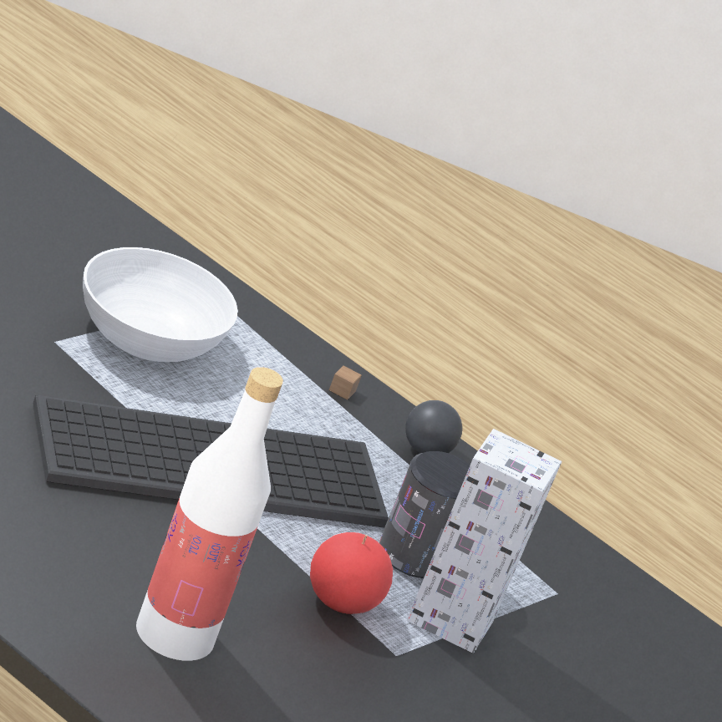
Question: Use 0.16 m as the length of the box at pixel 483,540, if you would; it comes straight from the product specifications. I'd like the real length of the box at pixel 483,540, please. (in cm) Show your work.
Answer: Real size ≈ 16.0 cm (given)
No estimate is needed, so the answer is 16.0 cm.
